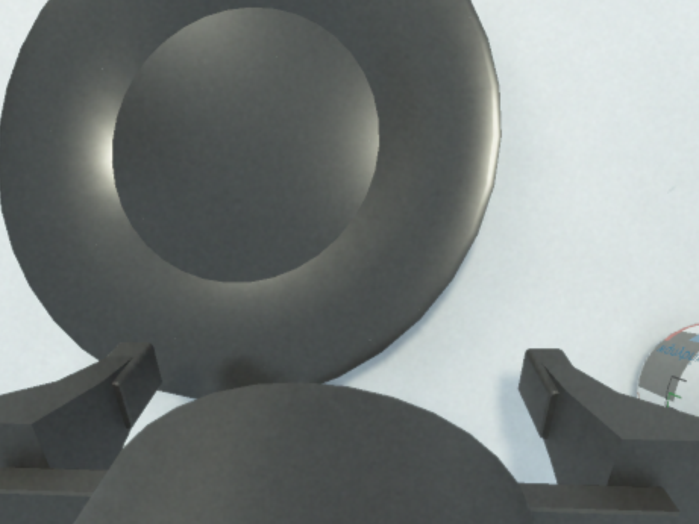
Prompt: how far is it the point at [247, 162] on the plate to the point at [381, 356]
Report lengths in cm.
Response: approx. 9.6 centimeters

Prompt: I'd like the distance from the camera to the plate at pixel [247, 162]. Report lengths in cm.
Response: approx. 17.5 centimeters

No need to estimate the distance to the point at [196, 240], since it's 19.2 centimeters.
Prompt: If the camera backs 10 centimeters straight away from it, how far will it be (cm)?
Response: 29.2 centimeters

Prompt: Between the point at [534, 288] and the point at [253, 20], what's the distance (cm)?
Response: approx. 17.2 centimeters

